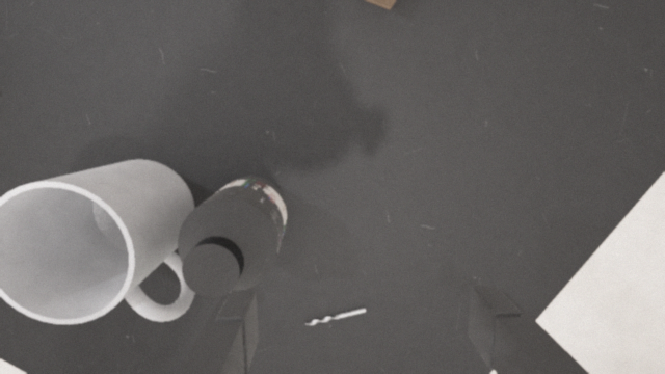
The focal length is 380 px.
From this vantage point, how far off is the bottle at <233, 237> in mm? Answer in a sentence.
Its depth is about 212 mm.

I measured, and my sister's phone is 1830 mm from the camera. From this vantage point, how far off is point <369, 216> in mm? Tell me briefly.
325 mm from the camera.

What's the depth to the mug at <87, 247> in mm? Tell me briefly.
Roughly 291 mm.

